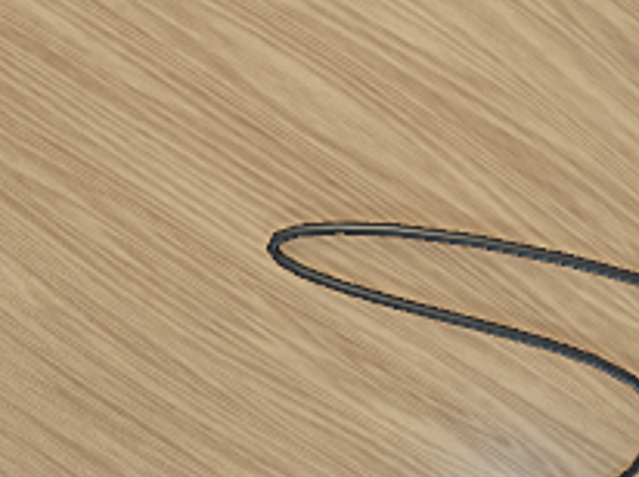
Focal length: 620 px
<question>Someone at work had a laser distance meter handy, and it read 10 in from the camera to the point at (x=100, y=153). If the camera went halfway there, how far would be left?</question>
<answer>5 in</answer>
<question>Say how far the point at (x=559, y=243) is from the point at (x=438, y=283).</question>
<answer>Roughly 2 in</answer>
